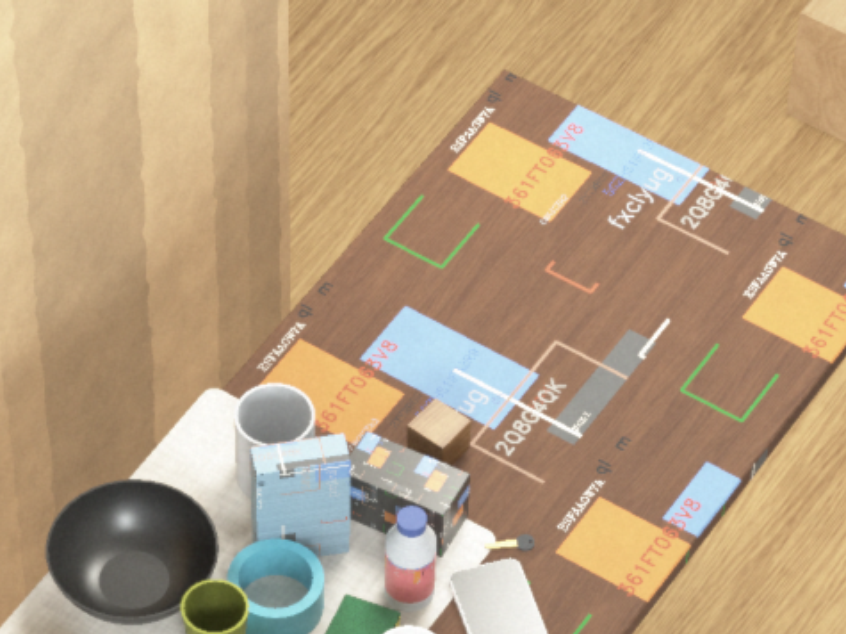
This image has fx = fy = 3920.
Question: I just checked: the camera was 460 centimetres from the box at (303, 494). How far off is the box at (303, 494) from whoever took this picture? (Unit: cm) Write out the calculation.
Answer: Depth = 460.0 cm (your figure)
There's nothing to calculate: the depth is 460.0 cm.
